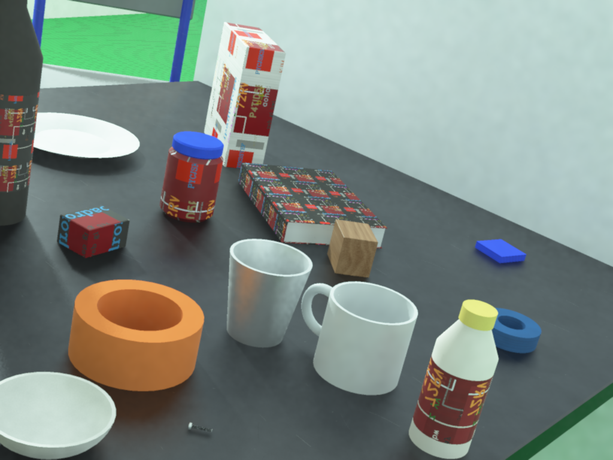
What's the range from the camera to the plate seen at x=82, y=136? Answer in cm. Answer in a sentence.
Seen from the camera, the plate seen at x=82, y=136 lies at a depth of 136.4 cm.
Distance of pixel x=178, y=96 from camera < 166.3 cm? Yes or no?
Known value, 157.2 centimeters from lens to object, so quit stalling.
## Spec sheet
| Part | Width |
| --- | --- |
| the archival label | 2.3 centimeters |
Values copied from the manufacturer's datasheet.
yes
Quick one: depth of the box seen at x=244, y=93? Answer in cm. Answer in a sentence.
The distance between the lens and the box seen at x=244, y=93 is 125.1 cm.
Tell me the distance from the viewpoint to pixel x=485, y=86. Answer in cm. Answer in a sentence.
Along the camera's viewing axis, pixel x=485, y=86 is 133.1 cm out.
